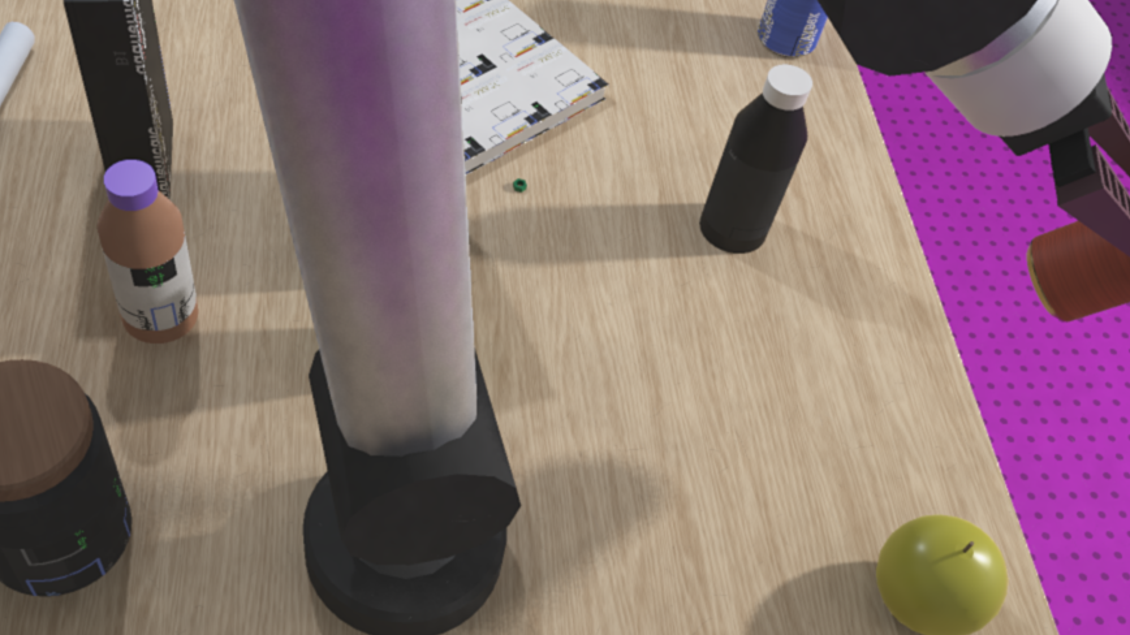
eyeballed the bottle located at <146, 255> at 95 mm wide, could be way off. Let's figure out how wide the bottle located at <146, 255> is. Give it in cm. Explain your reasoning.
Depth ≈ 74.6 cm
Edge pixels: (106, 261), (184, 241)
Apparent size = √((184 − 106)² + (261 − 241)²) = 81 px
Focal length ≈ 1190 px
Actual size = depth × apparent size / focal length = 74.6 × 81 / 1190 = 5.1 cm
